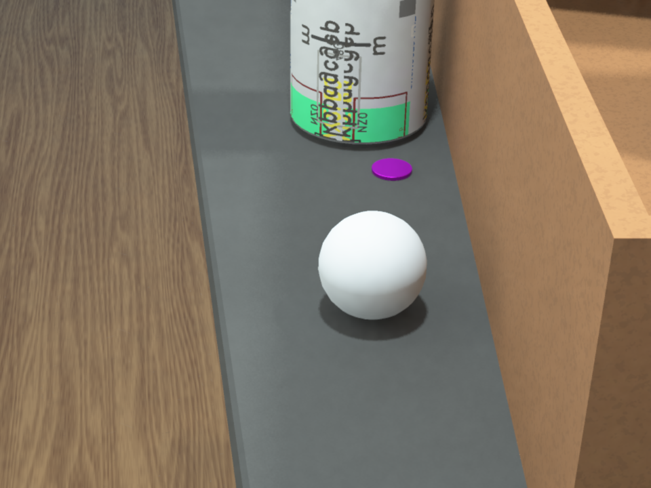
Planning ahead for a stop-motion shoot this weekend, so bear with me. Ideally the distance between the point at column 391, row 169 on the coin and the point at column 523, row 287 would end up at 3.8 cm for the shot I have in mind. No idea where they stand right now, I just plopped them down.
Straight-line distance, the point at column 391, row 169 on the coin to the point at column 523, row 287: 17.6 cm.
